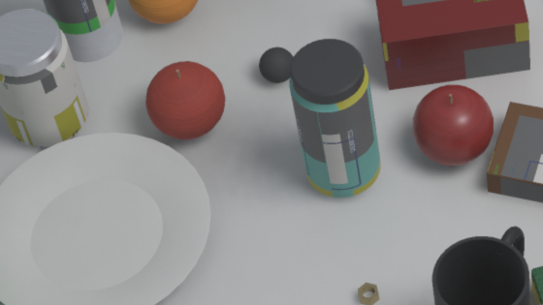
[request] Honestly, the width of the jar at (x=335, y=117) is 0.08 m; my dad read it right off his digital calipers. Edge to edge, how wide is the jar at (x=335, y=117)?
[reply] 0.08 m
